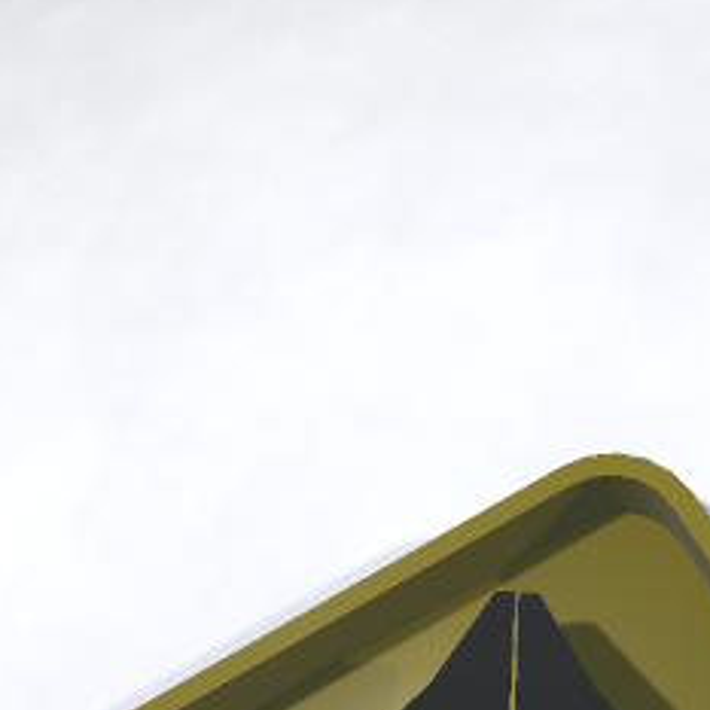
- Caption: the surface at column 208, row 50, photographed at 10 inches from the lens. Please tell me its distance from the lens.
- 10 inches
